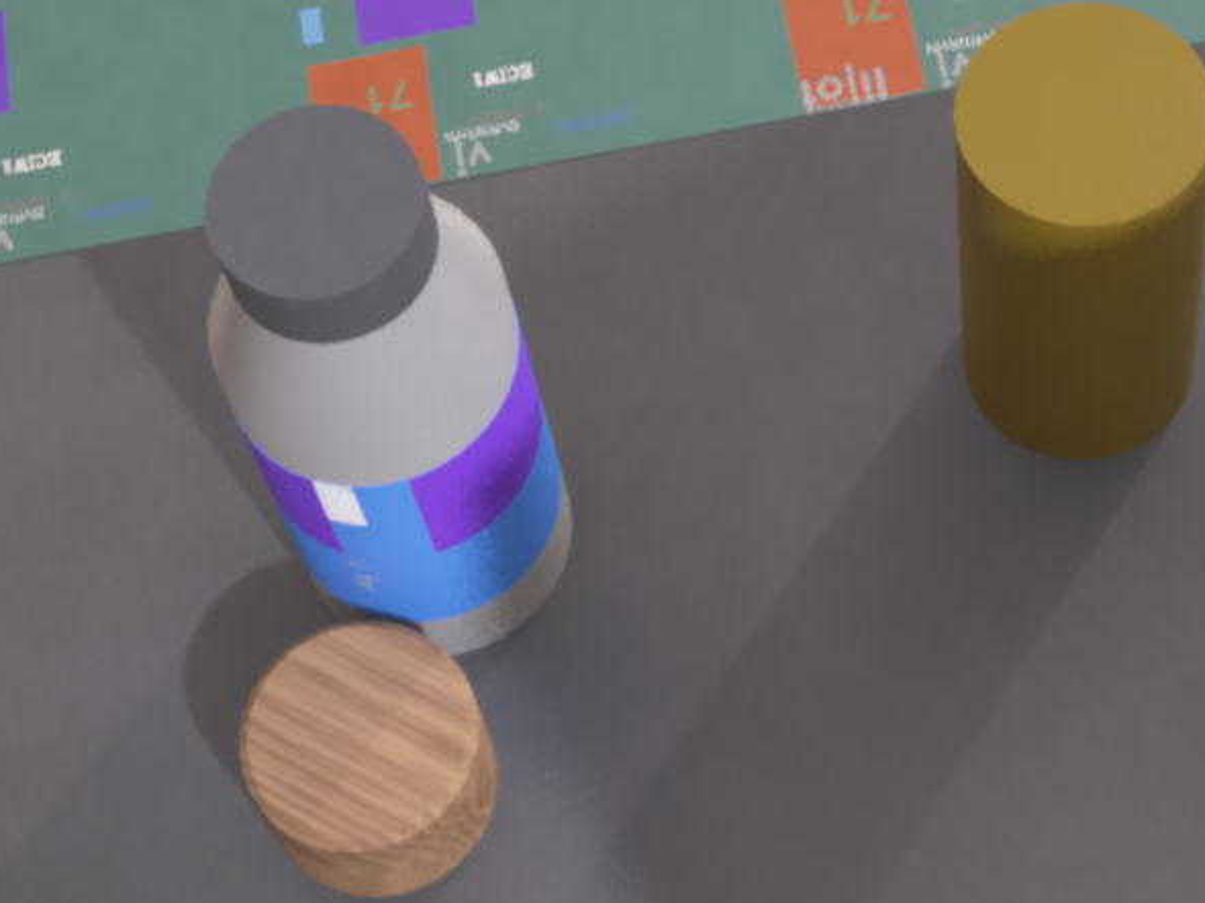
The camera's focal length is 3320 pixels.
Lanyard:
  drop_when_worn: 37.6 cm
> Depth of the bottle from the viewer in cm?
Roughly 45.5 cm.
